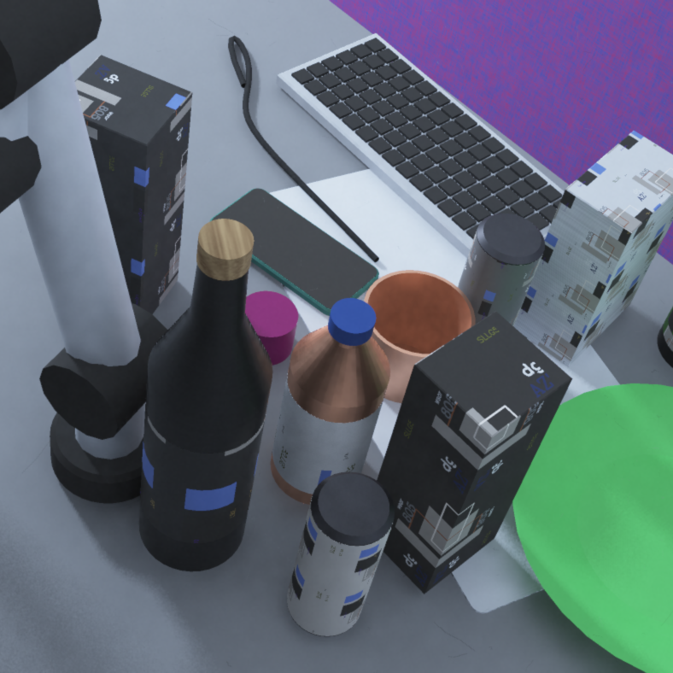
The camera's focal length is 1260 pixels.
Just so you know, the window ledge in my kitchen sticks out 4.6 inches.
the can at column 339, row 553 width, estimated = 2 inches
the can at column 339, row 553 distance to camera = 30.5 inches
